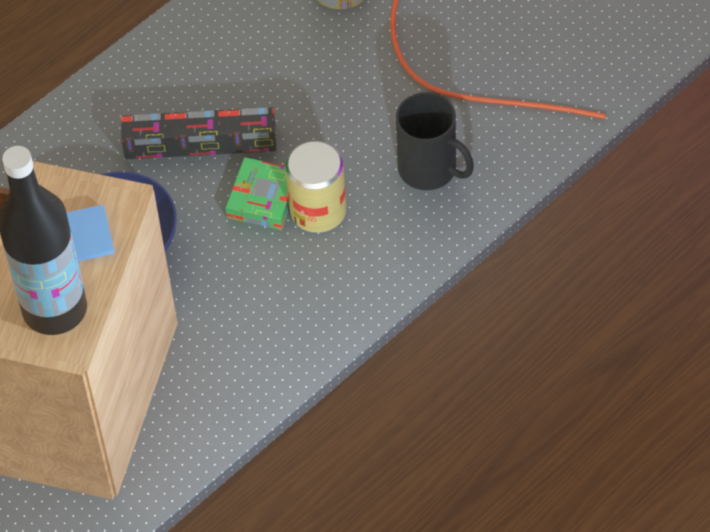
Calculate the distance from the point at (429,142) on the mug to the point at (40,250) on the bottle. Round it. around 0.7 m
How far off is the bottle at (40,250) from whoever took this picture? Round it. around 2.9 m
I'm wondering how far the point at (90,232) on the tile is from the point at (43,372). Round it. around 0.2 m
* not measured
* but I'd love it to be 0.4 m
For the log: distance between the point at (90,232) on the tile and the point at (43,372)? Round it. around 0.2 m
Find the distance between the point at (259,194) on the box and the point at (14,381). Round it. around 0.5 m
